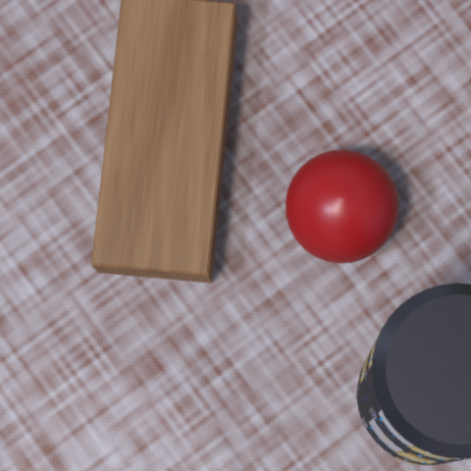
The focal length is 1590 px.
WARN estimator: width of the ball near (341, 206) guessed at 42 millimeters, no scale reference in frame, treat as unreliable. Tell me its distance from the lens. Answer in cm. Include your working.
Actual size ≈ 4.1 cm
Edges: (287, 197), (397, 215)
Size in the image = √((397 − 287)² + (215 − 197)²) = 111 px
Distance = focal length × actual size / size in the image = 1590 × 4.1 / 111 = 58.7 cm
